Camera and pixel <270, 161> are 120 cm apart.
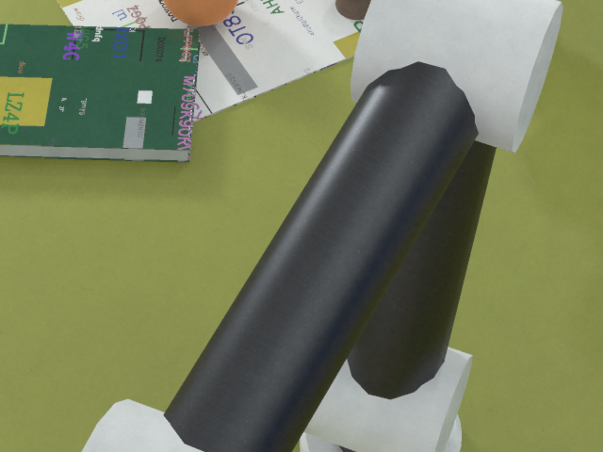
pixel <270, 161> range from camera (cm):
120
